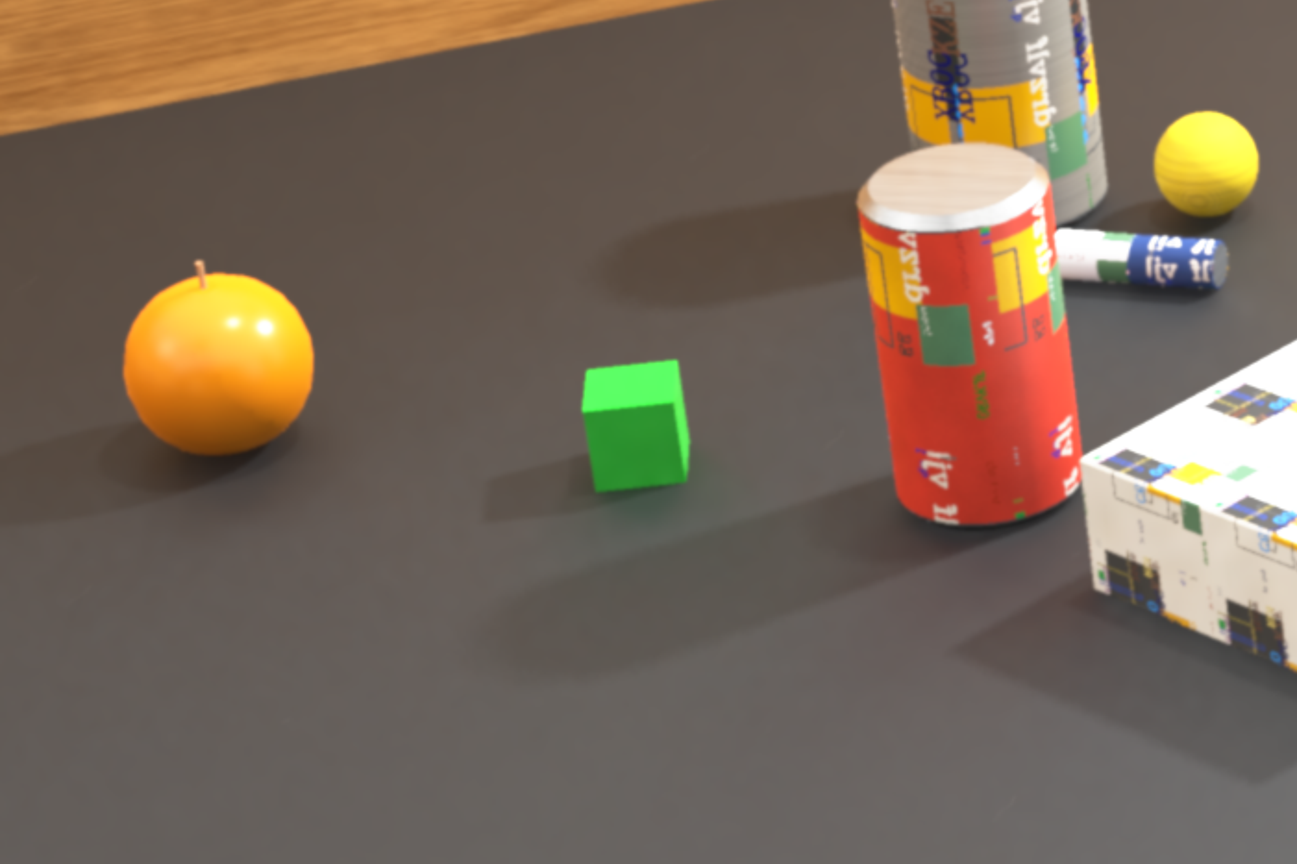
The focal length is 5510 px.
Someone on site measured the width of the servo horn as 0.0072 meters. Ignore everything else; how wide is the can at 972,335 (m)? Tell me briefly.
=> Close to 0.07 meters.
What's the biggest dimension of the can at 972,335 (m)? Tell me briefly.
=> About 0.13 meters, I think.
